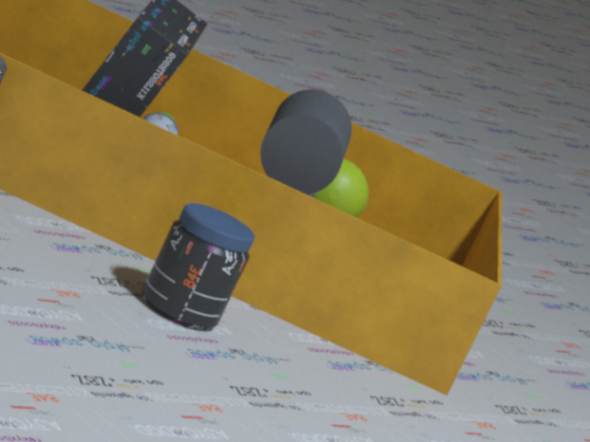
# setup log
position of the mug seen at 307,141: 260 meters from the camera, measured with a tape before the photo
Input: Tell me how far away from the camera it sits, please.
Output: That 260 meters doesn't fit this picture. I'd estimate 2.71 meters.
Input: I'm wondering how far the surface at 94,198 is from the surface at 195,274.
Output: about 0.2 meters
